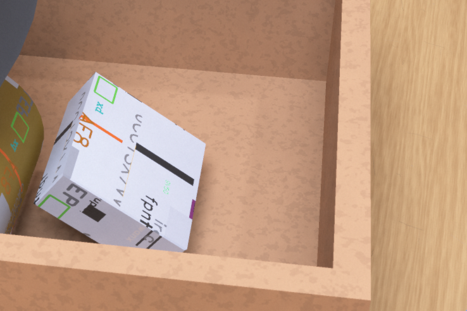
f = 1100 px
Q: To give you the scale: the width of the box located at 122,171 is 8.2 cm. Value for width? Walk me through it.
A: Real span = 8.2 cm (your figure)
Answer: 8.2 cm
